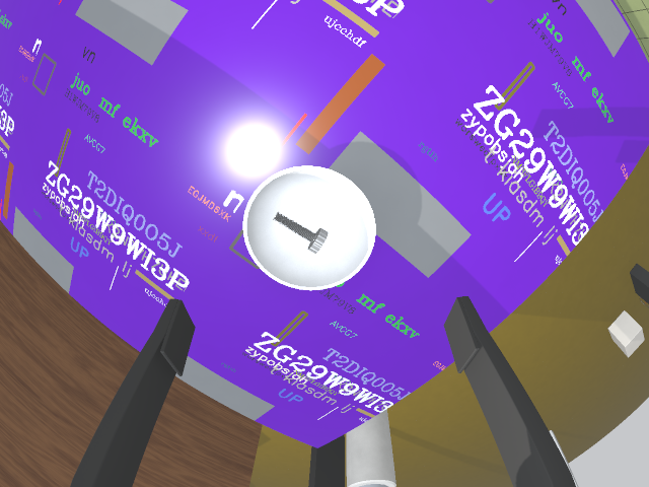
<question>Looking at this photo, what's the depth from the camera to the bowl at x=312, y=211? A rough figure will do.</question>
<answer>24 centimeters</answer>
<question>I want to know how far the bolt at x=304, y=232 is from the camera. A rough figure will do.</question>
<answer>23 centimeters</answer>
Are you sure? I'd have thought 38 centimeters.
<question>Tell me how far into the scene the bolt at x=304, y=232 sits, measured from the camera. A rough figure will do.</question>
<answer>23 centimeters</answer>
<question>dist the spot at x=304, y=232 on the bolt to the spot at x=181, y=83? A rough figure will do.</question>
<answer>16 centimeters</answer>
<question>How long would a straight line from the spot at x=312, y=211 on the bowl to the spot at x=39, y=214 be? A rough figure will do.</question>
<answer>33 centimeters</answer>
